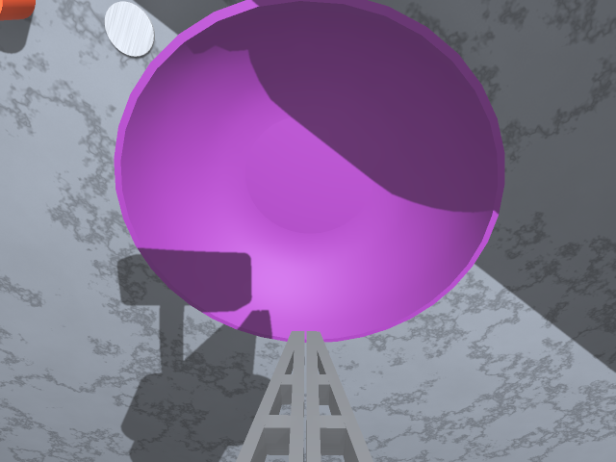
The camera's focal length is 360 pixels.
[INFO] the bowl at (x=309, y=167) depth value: 8 inches.
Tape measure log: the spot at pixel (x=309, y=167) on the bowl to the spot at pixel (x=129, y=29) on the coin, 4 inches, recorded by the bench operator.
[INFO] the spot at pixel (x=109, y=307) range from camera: 10 inches.
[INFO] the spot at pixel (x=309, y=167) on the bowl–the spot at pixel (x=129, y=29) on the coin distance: 4 inches.
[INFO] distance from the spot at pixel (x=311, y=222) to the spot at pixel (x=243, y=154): 2 inches.
